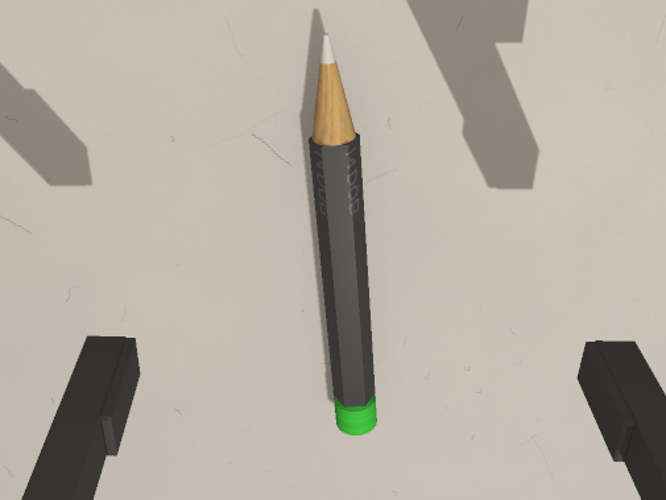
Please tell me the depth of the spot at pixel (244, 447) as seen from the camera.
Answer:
21.6 cm
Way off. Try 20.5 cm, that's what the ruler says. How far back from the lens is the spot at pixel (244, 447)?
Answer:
20.5 cm
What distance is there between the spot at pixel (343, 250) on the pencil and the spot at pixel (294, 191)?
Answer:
1.6 cm
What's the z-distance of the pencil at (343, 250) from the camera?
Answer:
16.2 cm
